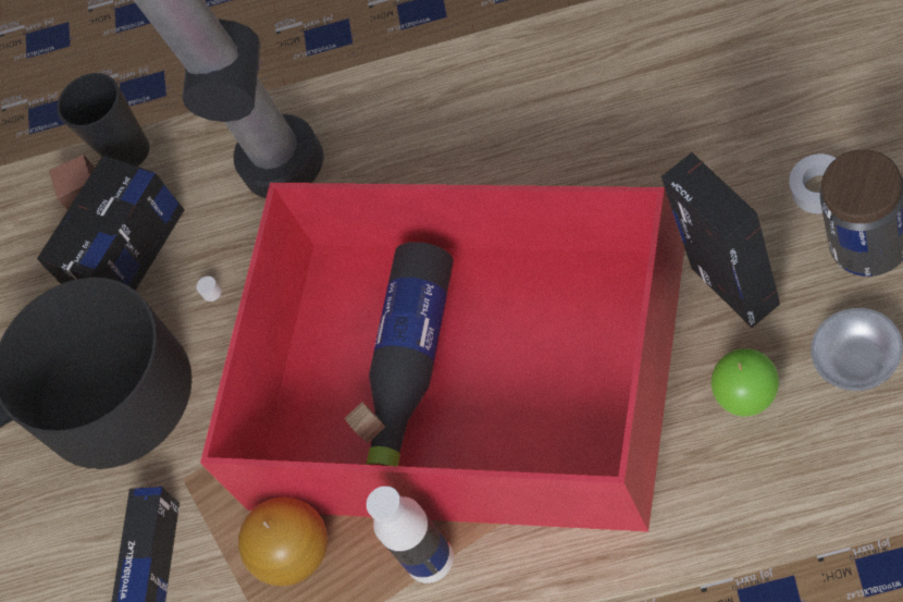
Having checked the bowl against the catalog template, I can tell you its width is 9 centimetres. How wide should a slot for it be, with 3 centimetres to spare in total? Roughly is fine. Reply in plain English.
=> That would be 12 centimetres.
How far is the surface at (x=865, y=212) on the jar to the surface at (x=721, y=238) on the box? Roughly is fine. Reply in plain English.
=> Straight line: 15 centimetres.
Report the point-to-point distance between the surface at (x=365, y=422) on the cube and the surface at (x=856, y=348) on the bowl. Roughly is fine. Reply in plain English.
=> Straight line: 49 centimetres.
